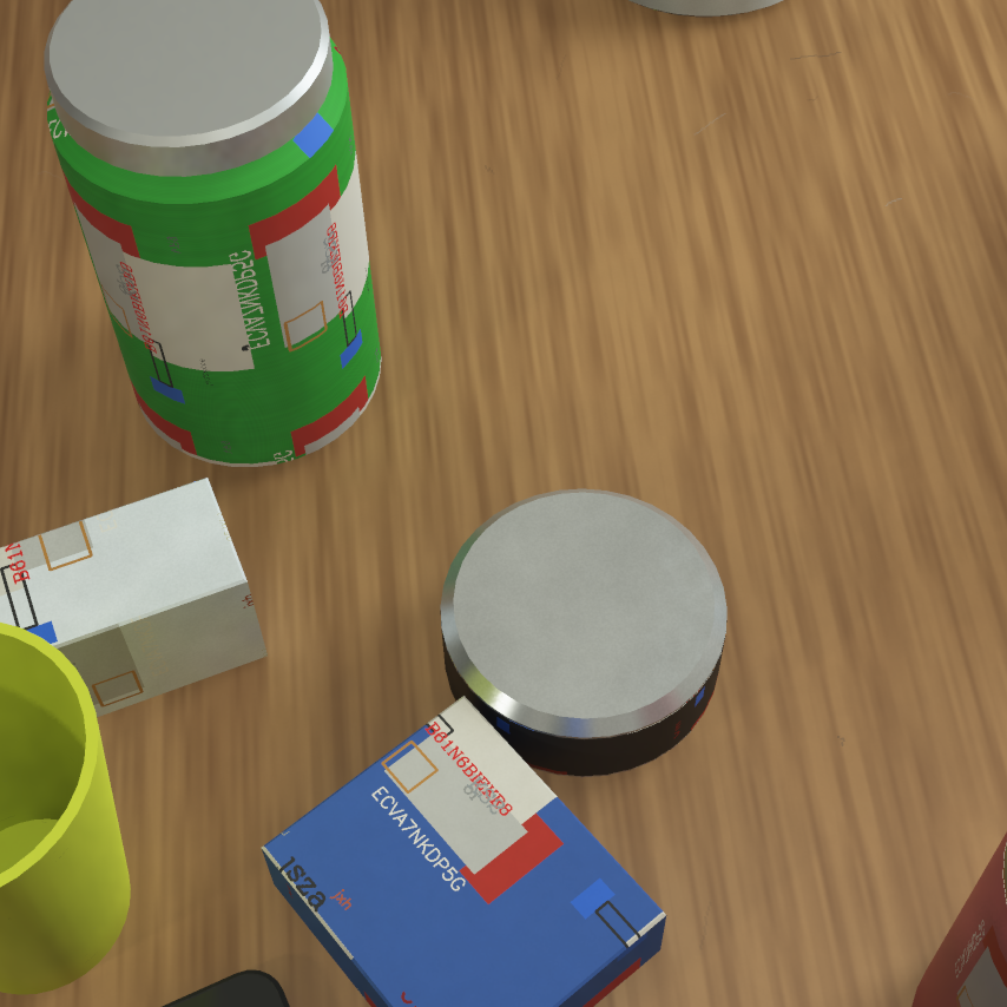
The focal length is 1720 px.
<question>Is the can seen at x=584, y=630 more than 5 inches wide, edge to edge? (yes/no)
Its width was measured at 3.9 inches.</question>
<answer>No</answer>
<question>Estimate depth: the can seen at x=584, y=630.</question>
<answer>Approximately 23.7 inches</answer>
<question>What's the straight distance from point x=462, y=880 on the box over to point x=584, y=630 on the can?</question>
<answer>Approximately 3.9 inches</answer>
